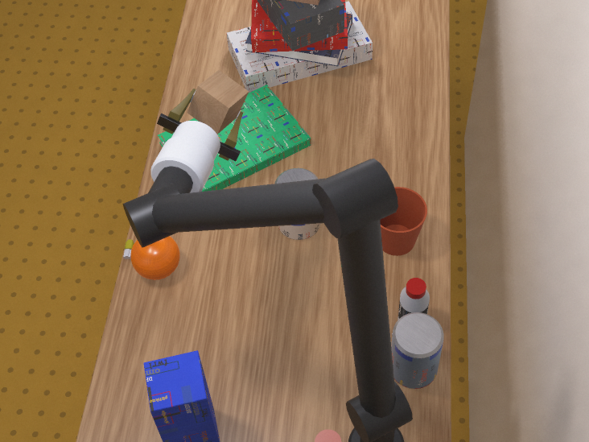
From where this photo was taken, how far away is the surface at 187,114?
172 cm
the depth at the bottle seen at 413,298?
136.6 cm
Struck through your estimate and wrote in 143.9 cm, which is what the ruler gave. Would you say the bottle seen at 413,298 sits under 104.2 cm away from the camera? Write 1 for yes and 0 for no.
0
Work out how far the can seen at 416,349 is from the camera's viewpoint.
136.7 cm
